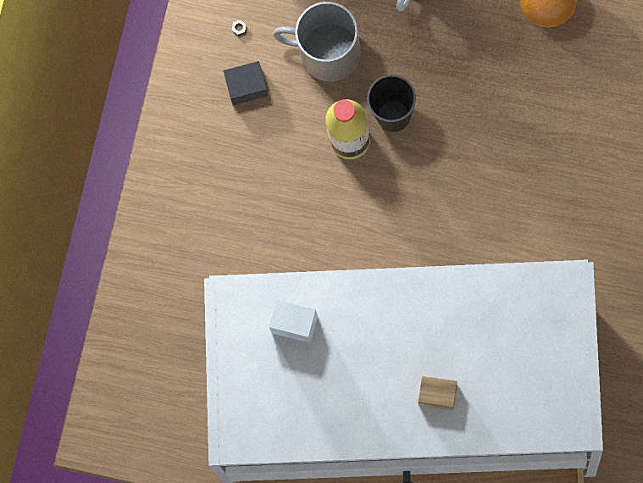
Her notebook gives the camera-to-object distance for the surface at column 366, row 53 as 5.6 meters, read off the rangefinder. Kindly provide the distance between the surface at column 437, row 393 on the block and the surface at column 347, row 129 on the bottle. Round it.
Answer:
The Euclidean distance from the surface at column 437, row 393 on the block to the surface at column 347, row 129 on the bottle measures 0.6 meters.
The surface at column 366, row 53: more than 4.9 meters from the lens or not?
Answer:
Yes.
